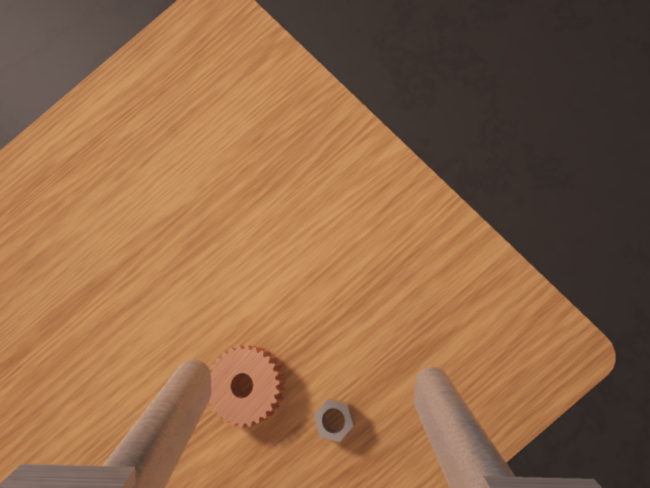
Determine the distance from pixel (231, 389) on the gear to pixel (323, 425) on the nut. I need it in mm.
Around 46 millimeters

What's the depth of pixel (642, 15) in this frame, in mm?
Around 223 millimeters

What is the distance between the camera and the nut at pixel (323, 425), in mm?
Around 198 millimeters

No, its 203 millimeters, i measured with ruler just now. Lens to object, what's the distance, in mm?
203 millimeters

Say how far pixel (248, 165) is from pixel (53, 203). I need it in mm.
Around 131 millimeters

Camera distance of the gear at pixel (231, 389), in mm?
Around 212 millimeters

